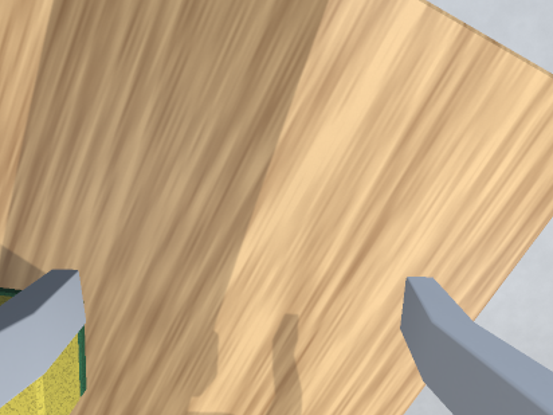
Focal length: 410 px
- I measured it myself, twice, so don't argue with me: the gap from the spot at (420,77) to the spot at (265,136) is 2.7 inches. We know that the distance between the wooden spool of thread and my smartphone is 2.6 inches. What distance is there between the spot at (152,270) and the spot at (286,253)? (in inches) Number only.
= 2.6
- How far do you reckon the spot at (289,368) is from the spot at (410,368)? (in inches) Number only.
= 2.4
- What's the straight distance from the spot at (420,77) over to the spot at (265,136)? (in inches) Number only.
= 2.7
